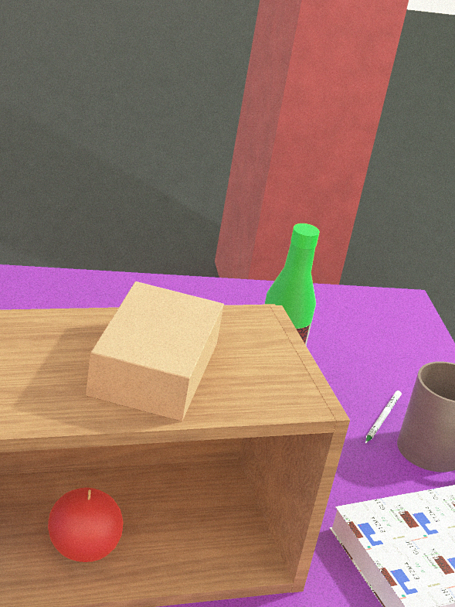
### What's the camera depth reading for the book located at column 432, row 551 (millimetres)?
about 1123mm

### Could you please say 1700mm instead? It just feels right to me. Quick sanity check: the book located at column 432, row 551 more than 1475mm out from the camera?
no

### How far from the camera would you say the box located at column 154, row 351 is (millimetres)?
about 939mm

